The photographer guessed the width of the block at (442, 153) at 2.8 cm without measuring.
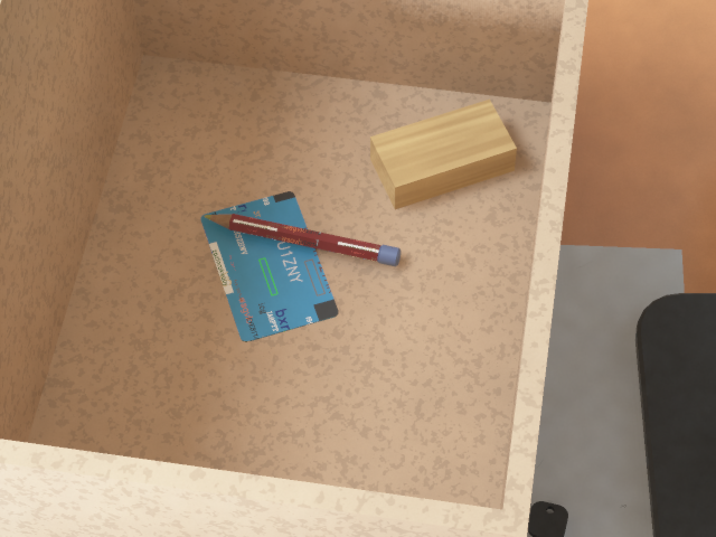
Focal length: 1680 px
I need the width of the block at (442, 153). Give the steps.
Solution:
Distance from the camera ≈ 93.4 cm
Edges: (431, 118), (455, 189)
Size in the image = √((455 - 431)² + (189 - 118)²) = 75 px
Real size = distance from the camera × size in the image / focal length = 93.4 × 75 / 1680 = 4.2 cm
